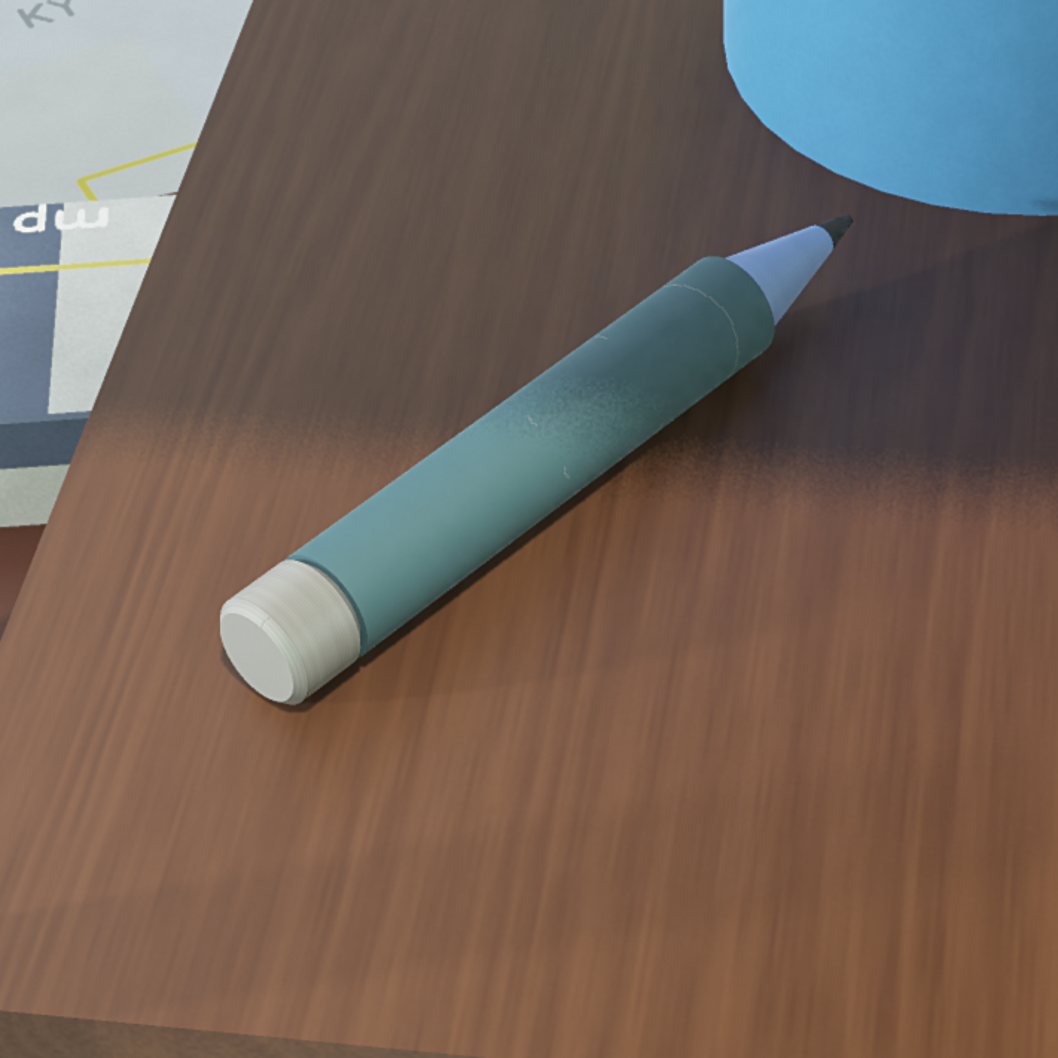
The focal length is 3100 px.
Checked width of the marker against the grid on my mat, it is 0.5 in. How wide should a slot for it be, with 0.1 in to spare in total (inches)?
0.6 in
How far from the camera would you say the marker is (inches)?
13.3 in
